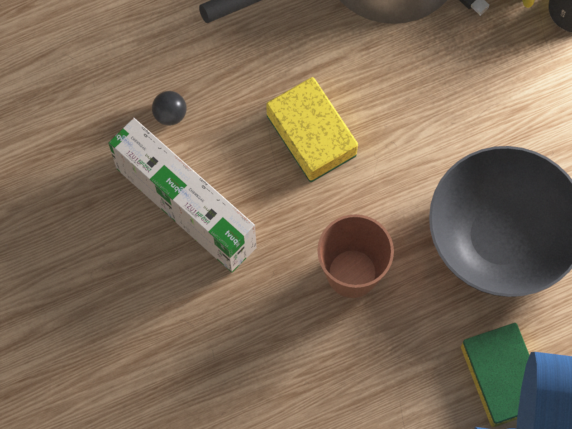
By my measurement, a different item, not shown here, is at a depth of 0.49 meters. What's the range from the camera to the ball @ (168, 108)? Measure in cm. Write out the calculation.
True span ≈ 3.9 cm
Opposite edges: (152, 108), (186, 108)
Span in pixels = 186 − 152 = 34 px
Focal length ≈ 1510 px
Distance from the camera = focal length × true span / span in pixels = 1510 × 3.9 / 34 = 173.2 cm
